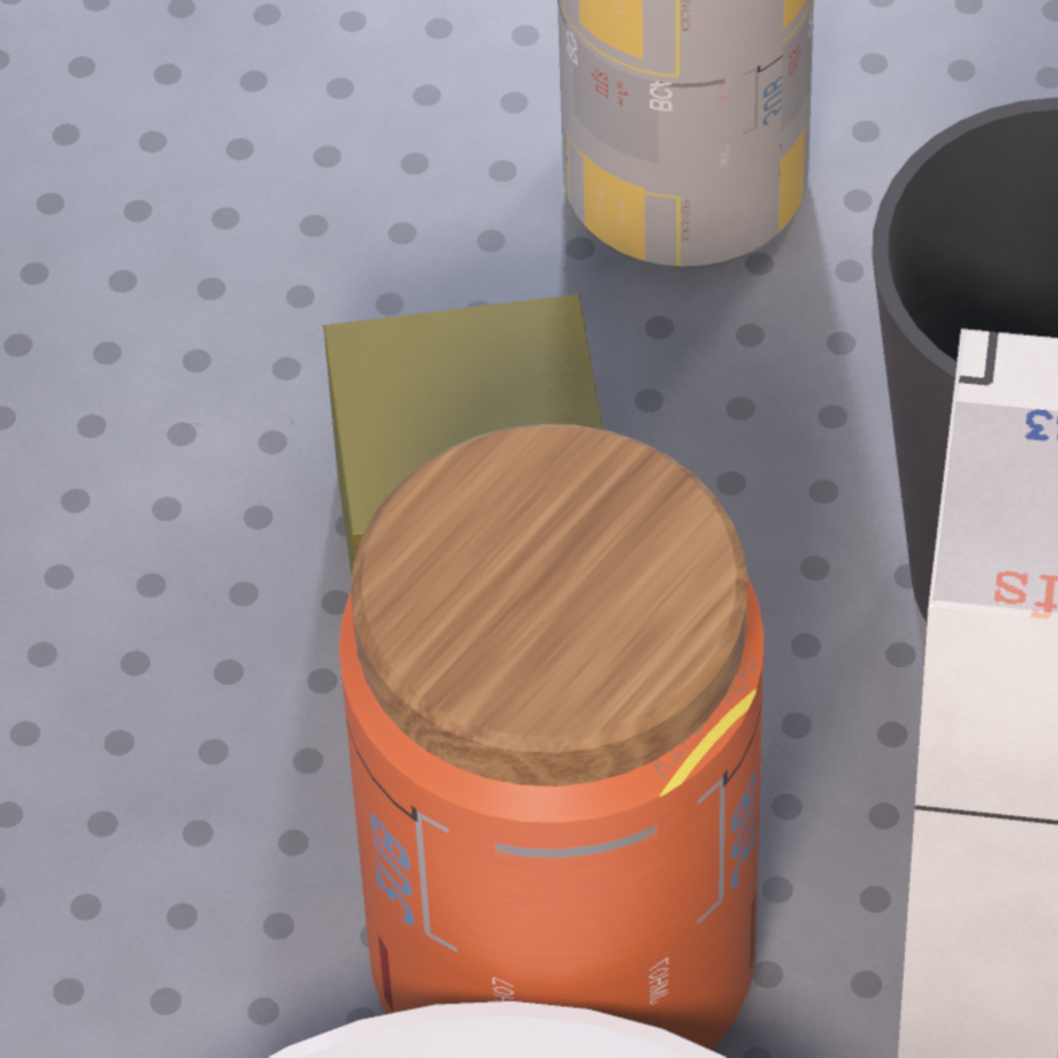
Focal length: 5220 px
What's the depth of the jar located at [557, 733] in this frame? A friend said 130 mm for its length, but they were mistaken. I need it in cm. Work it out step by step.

Real size ≈ 10.9 cm
Endpoints: (543, 1004), (556, 425)
Size in pixels = sqrt((556 - 543)^2 + (1004 - 425)^2) = 579 px
Depth = focal length * real size / size in pixels = 5220 * 10.9 / 579 = 98.3 cm
